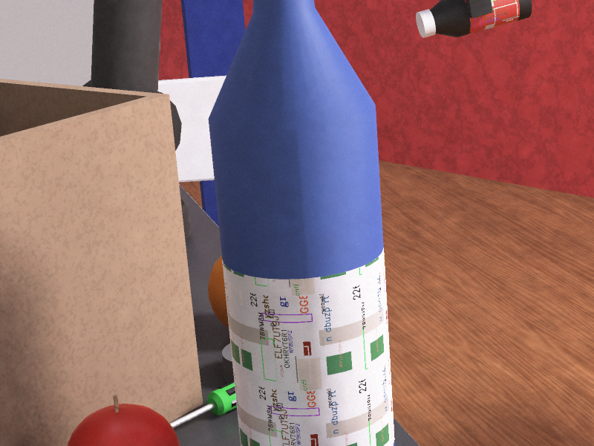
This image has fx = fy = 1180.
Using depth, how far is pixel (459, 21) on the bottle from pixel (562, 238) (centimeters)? The vector from pixel (459, 21) on the bottle to pixel (562, 238) has a length of 263.3 cm.
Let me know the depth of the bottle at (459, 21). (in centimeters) Measured from the camera, the bottle at (459, 21) is 132.8 cm away.
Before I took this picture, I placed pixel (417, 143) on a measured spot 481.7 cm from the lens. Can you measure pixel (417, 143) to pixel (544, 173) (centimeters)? Pixel (417, 143) and pixel (544, 173) are 62.3 cm apart.
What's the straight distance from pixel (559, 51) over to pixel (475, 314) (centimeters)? Taking depth into account, pixel (559, 51) and pixel (475, 314) are 133.1 cm apart.
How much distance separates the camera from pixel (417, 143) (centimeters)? The camera depth at pixel (417, 143) is 481.7 cm.
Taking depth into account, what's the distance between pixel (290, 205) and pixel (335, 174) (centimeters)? A string stretched from pixel (290, 205) to pixel (335, 174) would measure 2.7 cm.
